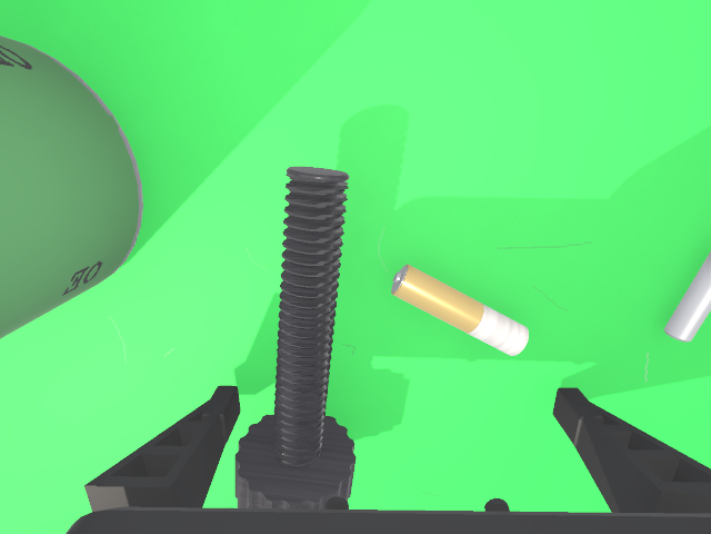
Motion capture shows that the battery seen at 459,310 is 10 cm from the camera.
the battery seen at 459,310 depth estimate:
10 cm
